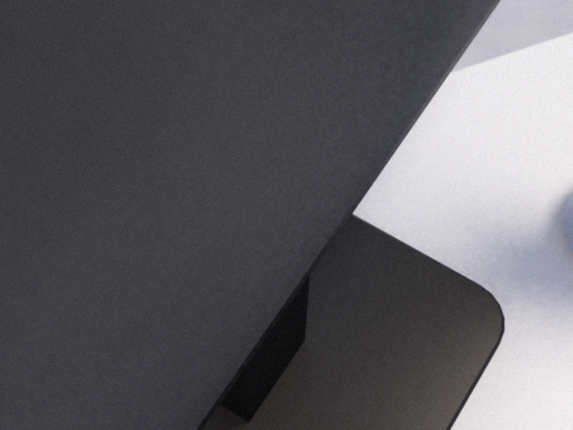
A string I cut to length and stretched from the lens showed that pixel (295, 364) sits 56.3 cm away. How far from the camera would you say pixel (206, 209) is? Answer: 28.6 cm
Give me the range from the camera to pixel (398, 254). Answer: 59.5 cm
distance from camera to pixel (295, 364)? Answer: 56.3 cm
